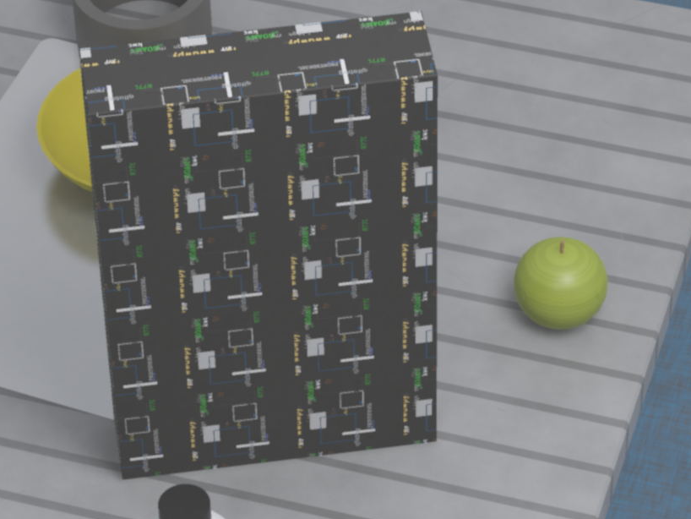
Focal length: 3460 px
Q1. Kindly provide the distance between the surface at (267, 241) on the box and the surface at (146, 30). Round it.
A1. That's roughly 0.4 metres.

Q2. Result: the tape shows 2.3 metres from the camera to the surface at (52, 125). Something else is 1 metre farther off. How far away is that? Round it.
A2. That comes to 3.3 metres.

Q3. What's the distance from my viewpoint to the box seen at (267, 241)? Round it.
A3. The camera is 2 metres from the box seen at (267, 241).

